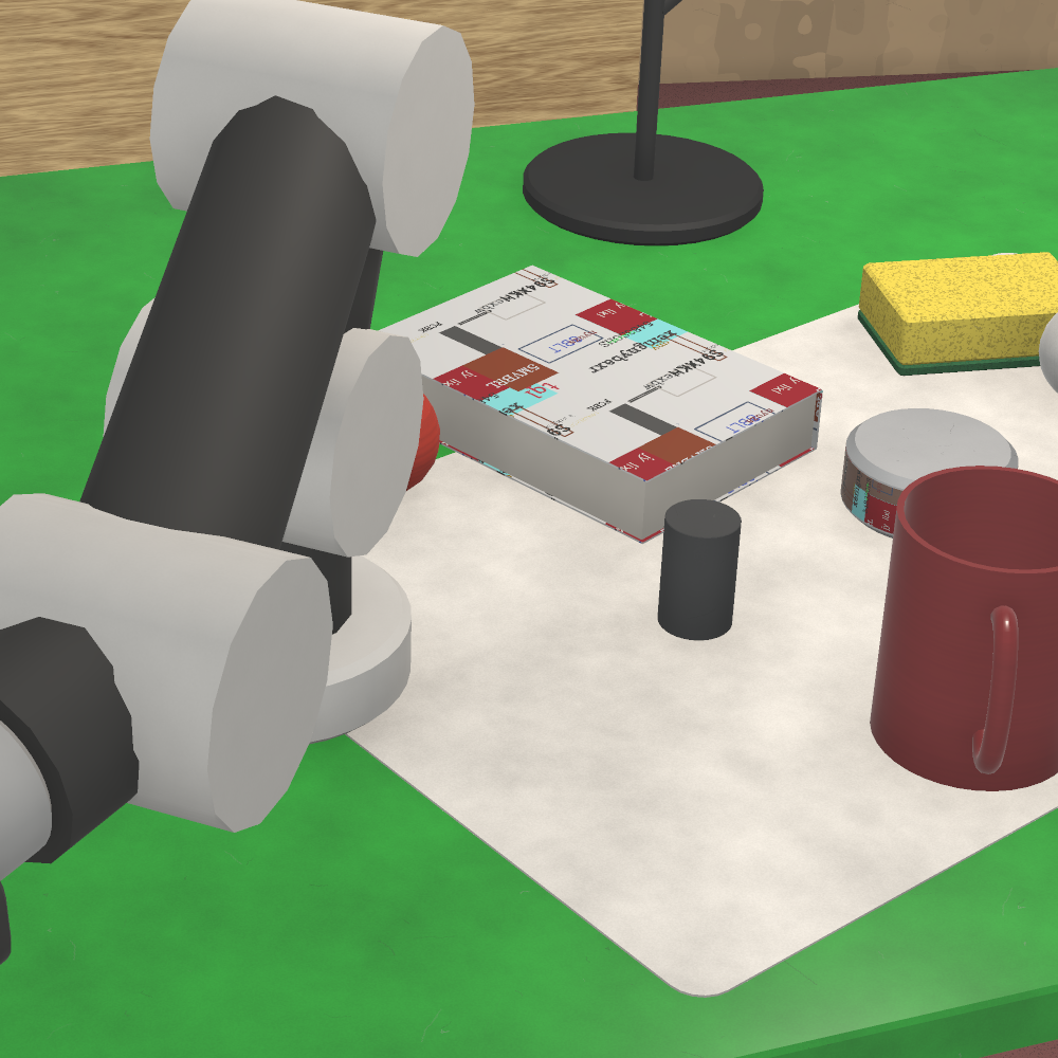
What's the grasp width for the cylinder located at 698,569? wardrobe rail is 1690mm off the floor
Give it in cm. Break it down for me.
Distance ≈ 119.1 cm
Edge pixels: (661, 566), (735, 572)
Size in pixels = √((735 - 661)² + (572 - 566)²) = 74 px
Focal length ≈ 2630 px
True size = distance · size in pixels / focal length = 119.1 · 74 / 2630 = 3.4 cm
